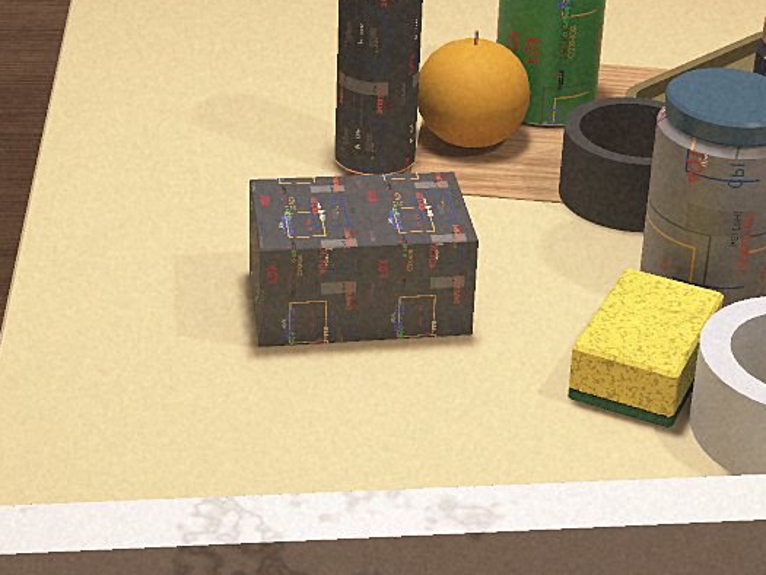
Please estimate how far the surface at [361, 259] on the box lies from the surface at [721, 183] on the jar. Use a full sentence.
The distance from the surface at [361, 259] on the box to the surface at [721, 183] on the jar is 8 inches.
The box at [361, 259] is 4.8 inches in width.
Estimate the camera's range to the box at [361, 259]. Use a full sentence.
In camera coordinates, the box at [361, 259] has a depth of 36.5 inches.
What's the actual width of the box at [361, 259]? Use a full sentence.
The width across the box at [361, 259] works out to 4.8 inches.
